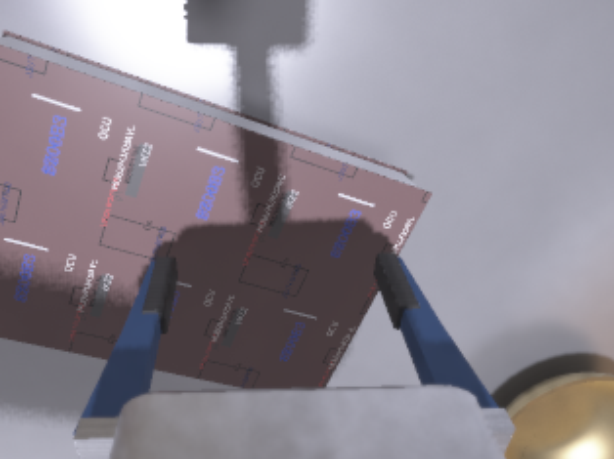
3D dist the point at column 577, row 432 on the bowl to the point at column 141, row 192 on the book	30.5 cm
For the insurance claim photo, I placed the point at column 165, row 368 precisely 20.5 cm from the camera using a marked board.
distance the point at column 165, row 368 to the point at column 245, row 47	14.3 cm
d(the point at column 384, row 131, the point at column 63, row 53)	13.3 cm
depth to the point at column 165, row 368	20.5 cm
